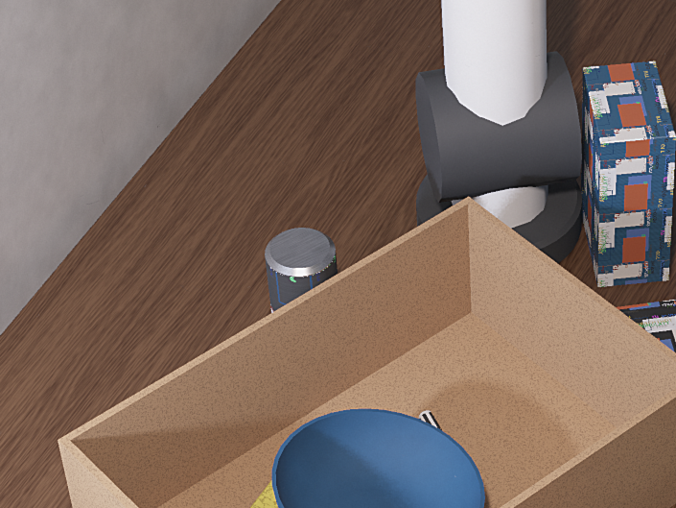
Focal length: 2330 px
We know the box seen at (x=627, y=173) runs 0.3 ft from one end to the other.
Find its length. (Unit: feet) 0.3
